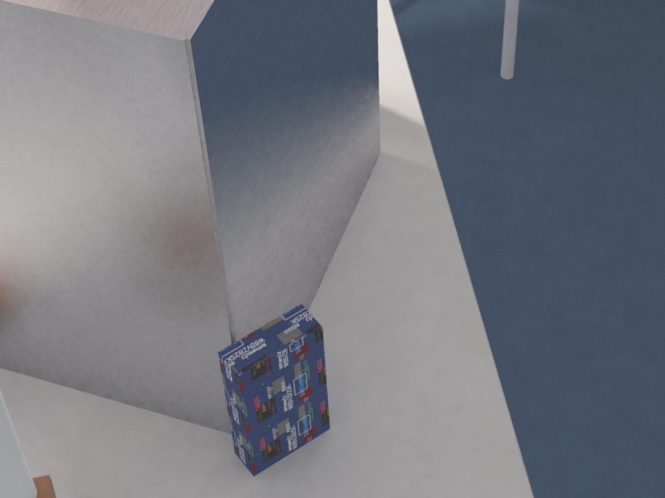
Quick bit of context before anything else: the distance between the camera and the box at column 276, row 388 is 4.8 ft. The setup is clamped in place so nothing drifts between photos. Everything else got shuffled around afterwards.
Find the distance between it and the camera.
4.8 ft
